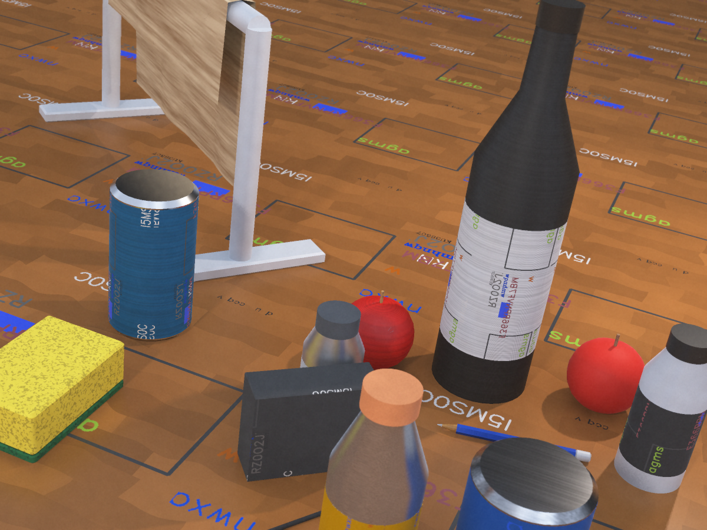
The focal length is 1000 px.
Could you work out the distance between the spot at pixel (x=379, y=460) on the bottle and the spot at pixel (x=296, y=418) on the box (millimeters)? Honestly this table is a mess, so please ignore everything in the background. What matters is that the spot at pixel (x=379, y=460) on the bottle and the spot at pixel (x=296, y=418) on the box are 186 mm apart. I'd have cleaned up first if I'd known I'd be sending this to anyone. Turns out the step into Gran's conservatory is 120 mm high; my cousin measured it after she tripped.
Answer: 186 mm
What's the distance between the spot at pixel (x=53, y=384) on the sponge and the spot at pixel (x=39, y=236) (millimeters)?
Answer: roughly 325 mm
